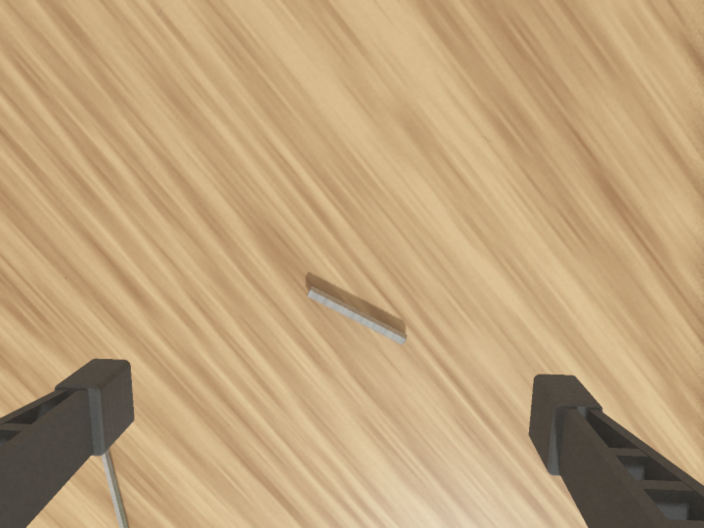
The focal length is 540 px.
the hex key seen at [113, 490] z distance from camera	8.5 inches.
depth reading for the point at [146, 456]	8.5 inches.
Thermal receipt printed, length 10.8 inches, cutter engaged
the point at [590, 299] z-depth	7.5 inches.
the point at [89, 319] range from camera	8.1 inches.
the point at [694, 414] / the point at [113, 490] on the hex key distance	8.8 inches.
